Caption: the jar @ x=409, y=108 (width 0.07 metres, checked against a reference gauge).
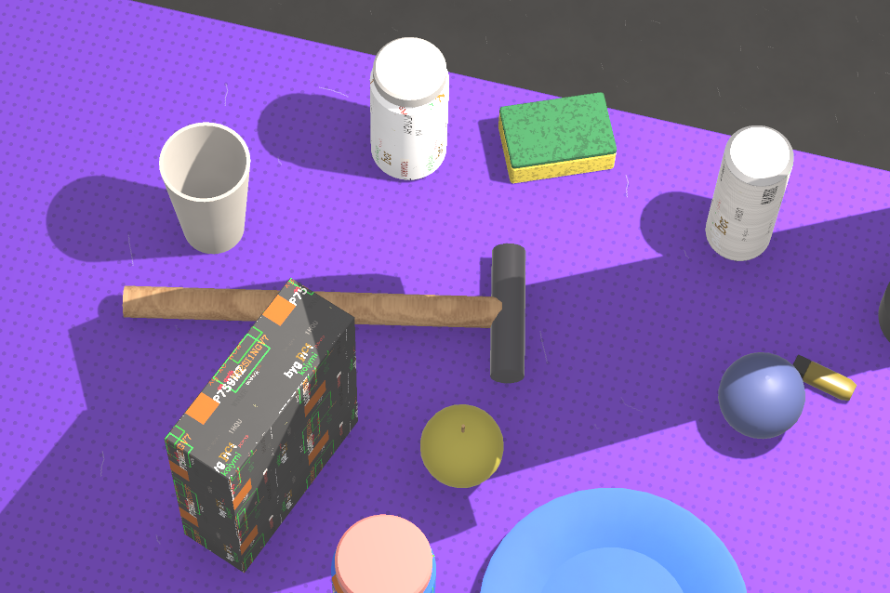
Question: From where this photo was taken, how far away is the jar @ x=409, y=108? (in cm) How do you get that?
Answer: Physical size: about 7.0 cm (from the question)
Opposite edges: (370, 108), (447, 108)
Size in the image = 447 - 370 = 77 px
Focal length: about 2460 px
Depth = focal length * physical size / size in the image = 2460 * 7.0 / 77 = 223.6 cm
